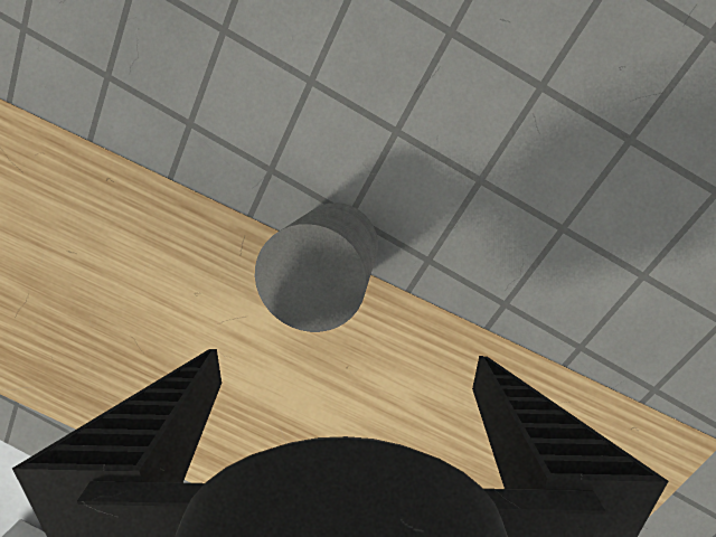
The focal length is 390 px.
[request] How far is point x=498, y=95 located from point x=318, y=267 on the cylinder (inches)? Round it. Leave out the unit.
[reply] 5
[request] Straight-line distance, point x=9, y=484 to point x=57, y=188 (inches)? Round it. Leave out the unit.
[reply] 67
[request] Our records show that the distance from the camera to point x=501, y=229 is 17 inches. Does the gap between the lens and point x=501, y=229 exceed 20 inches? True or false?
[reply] False.
